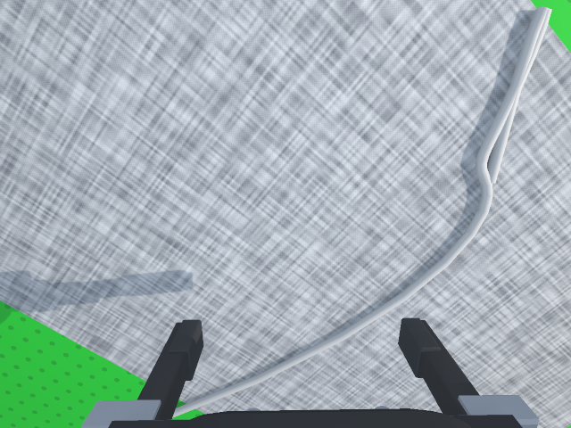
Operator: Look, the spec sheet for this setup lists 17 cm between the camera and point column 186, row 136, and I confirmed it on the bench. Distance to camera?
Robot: It's 17 cm.
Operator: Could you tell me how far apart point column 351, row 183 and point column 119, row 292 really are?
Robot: 17.3 cm
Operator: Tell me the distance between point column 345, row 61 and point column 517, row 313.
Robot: Straight line: 21.3 cm.
